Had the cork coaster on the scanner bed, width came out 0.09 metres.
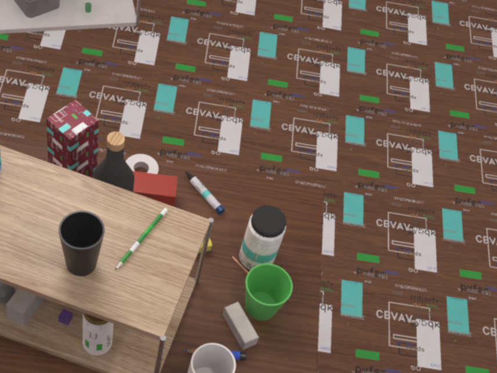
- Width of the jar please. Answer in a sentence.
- Measured across, the jar comes to 0.07 metres.
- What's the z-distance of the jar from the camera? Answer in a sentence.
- The camera is separated from the jar by 1.63 metres.
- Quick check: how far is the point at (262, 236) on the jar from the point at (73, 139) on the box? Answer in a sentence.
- In the real scene, the point at (262, 236) on the jar and the point at (73, 139) on the box are separated by 0.39 metres, point to point.
